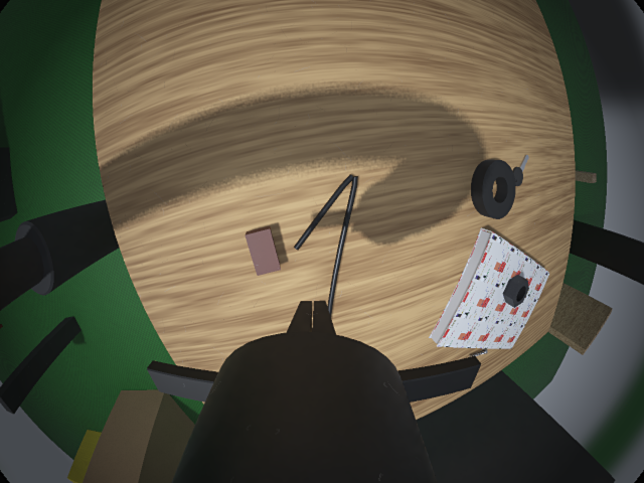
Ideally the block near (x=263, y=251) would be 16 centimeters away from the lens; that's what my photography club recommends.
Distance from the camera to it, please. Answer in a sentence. The distance from the camera to the block near (x=263, y=251) is 20 centimeters.
